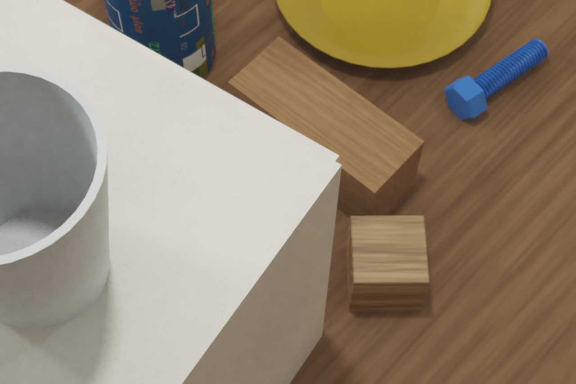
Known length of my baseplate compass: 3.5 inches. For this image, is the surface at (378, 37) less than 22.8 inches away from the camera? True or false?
false
